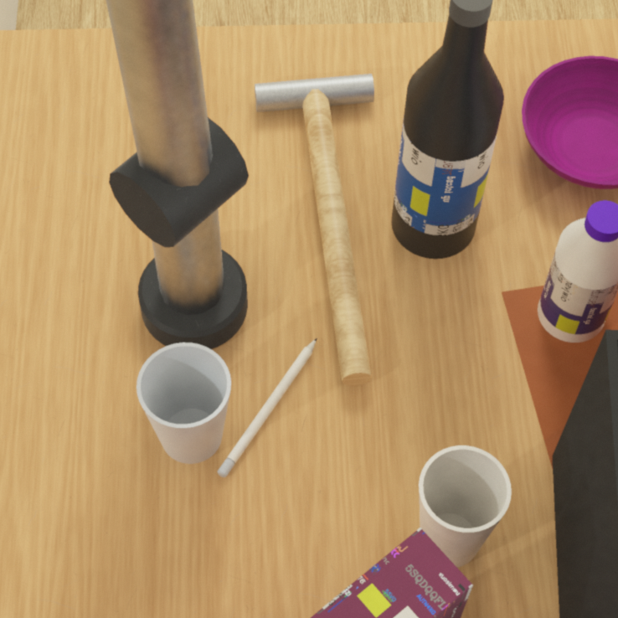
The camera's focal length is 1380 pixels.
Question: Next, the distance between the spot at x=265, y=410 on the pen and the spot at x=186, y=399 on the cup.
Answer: 0.07 m.

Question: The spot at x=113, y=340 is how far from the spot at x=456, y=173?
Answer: 0.32 m.

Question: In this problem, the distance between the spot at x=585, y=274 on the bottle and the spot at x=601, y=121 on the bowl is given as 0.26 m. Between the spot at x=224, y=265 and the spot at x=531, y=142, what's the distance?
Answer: 0.3 m.

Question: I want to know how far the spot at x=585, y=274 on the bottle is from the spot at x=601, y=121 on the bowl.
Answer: 0.26 m.

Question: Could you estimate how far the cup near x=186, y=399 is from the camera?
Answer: 1.14 m.

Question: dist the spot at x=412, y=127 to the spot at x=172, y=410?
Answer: 0.31 m.

